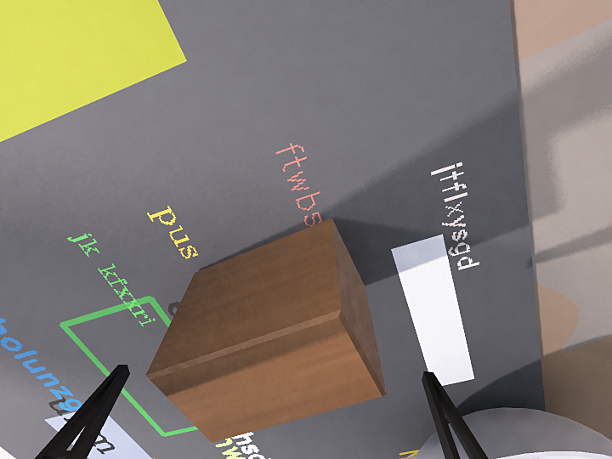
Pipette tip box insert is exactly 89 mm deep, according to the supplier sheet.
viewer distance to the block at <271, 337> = 92 mm
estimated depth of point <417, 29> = 101 mm
